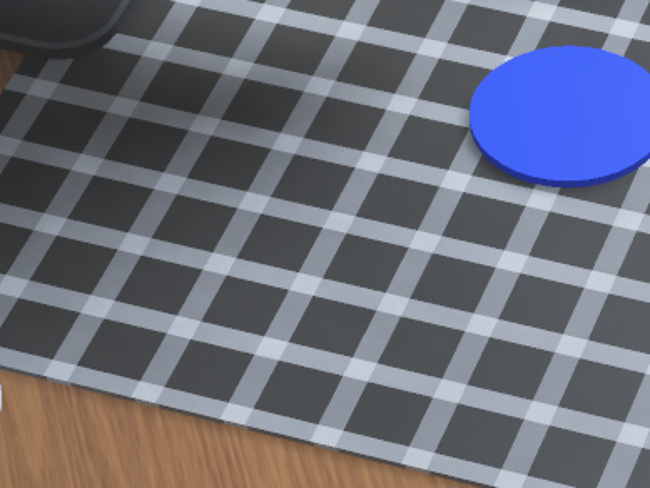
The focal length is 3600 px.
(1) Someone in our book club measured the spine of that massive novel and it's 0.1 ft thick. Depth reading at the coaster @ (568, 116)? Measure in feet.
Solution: Around 5.1 ft.
